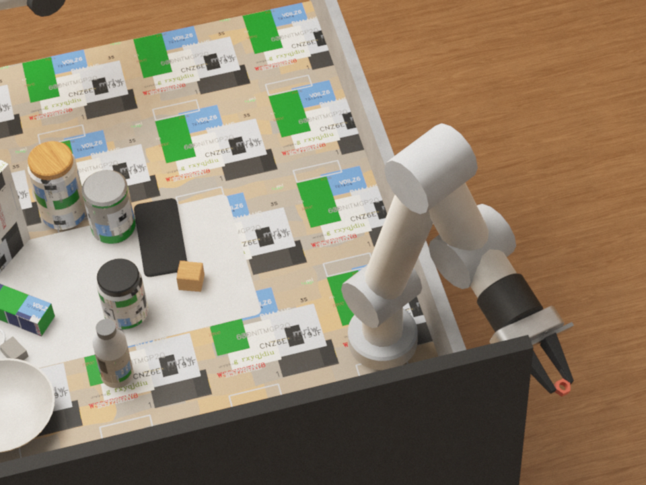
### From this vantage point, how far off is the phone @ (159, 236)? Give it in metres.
2.85 m

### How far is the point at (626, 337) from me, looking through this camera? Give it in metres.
3.53 m

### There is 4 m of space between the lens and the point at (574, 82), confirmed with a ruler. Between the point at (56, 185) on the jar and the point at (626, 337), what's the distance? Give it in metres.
1.33 m

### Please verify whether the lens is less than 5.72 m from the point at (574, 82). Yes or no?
Yes

